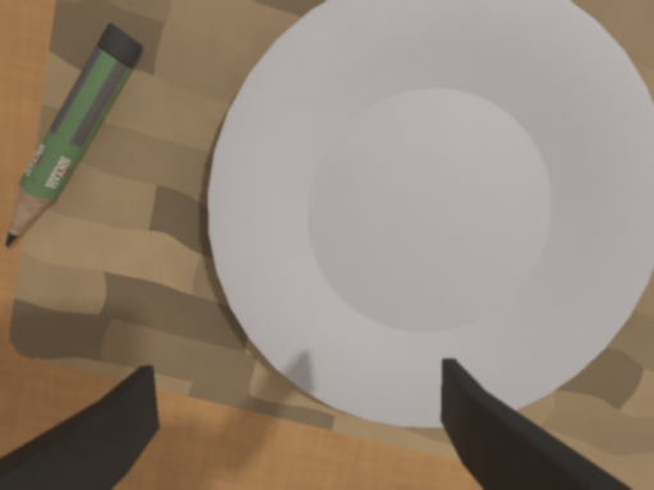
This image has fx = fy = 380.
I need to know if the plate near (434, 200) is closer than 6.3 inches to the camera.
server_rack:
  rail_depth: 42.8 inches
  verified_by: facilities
no
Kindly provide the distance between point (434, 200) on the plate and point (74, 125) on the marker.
8 inches
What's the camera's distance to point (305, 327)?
8.8 inches
